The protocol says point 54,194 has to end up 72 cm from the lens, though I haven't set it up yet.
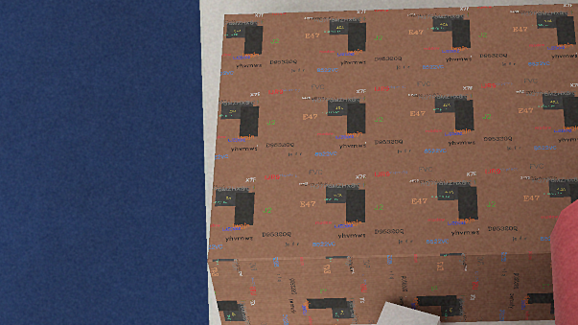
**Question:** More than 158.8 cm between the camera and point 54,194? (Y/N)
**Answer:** Y

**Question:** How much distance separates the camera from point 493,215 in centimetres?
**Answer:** 82

